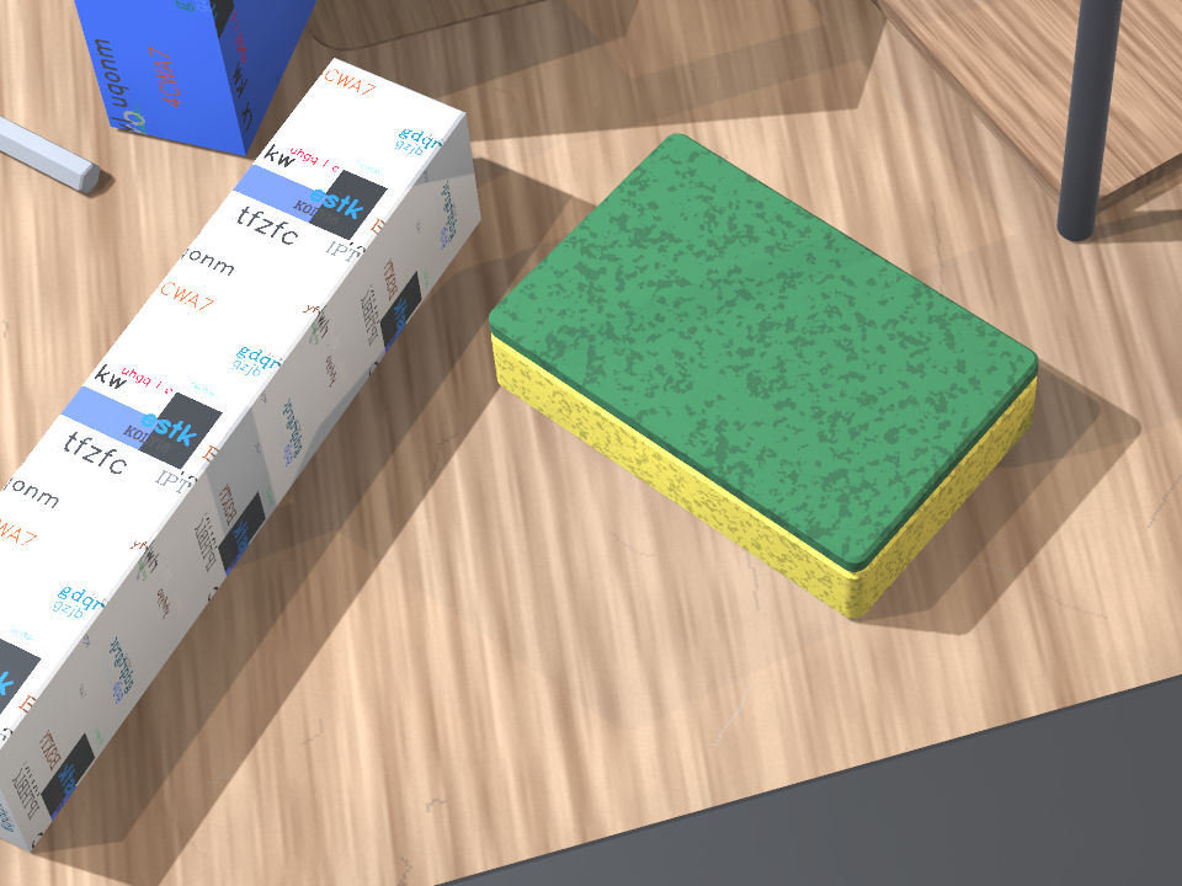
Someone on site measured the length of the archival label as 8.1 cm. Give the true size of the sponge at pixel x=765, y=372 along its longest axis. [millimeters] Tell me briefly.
The span of the sponge at pixel x=765, y=372 along its longest direction is 114mm.
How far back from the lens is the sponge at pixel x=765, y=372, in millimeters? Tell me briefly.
The camera sees the sponge at pixel x=765, y=372 at a depth of 757mm.
